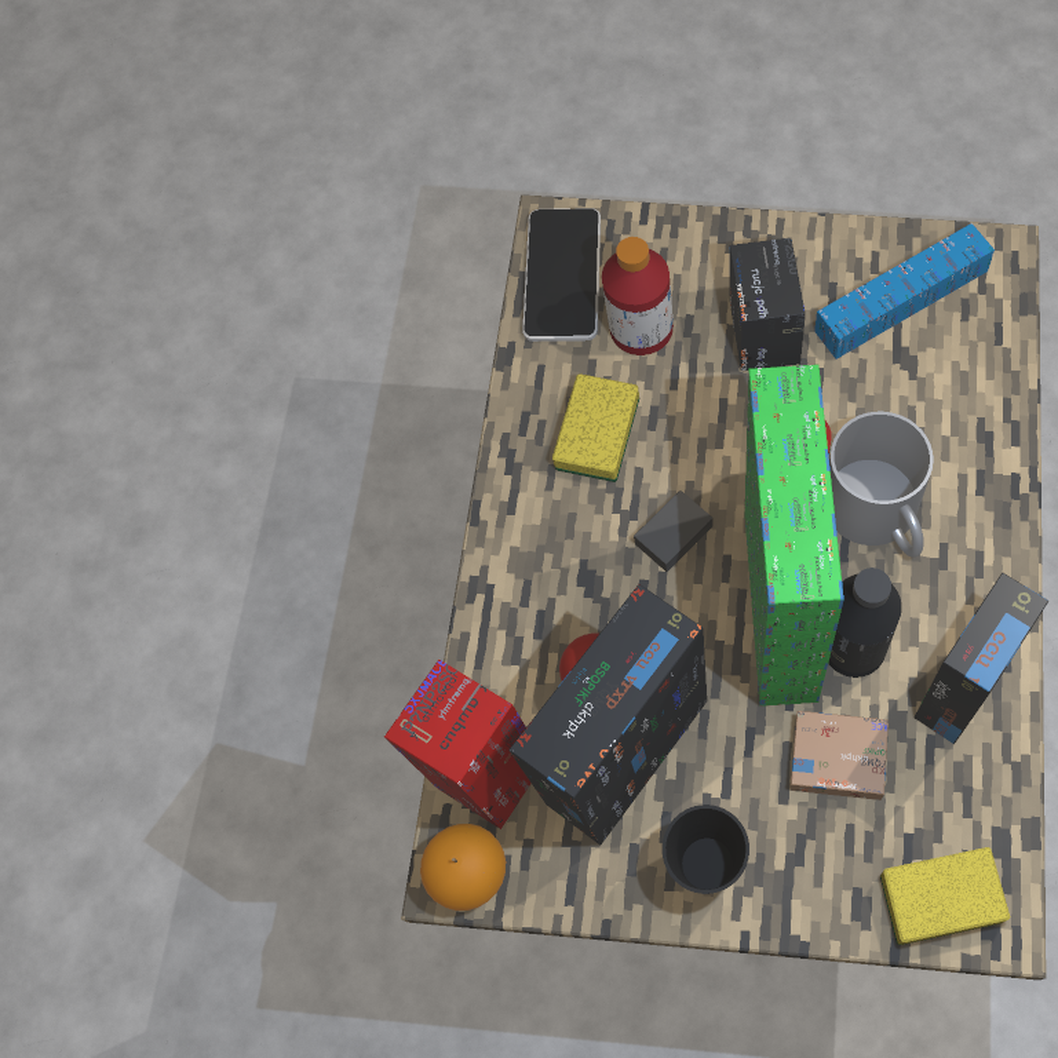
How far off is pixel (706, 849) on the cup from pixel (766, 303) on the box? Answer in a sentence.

The vector from pixel (766, 303) on the box to pixel (706, 849) on the cup has a length of 503 millimeters.

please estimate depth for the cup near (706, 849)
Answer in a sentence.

Seen from the camera, the cup near (706, 849) lies at a depth of 1152 millimeters.

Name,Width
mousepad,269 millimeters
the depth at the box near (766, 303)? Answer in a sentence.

The distance between the lens and the box near (766, 303) is 1249 millimeters.

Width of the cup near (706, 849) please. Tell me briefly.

The cup near (706, 849) has a width of 71 millimeters.

